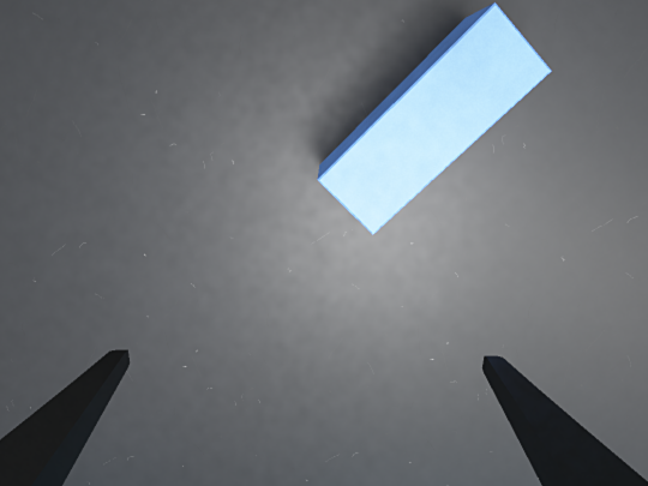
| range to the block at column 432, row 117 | 0.223 m |
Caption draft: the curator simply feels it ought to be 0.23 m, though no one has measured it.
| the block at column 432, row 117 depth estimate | 0.223 m |
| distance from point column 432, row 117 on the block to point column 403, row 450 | 0.242 m |
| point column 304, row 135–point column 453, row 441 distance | 0.239 m |
